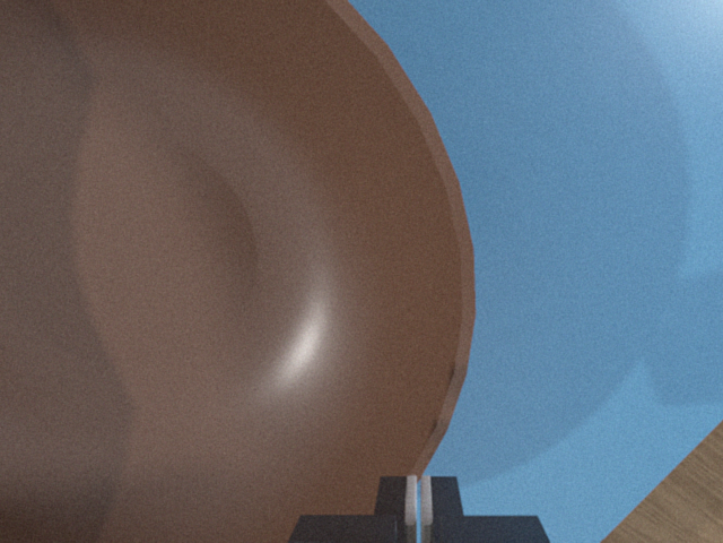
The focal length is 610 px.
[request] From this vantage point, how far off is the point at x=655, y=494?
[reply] About 1193 millimetres.
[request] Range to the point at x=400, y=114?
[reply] About 124 millimetres.
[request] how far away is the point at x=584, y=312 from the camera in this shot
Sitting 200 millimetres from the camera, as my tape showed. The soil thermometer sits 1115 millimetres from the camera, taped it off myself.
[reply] 200 millimetres.
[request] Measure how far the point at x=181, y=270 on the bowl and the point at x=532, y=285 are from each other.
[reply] About 109 millimetres.
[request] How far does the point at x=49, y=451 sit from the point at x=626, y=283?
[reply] About 186 millimetres.
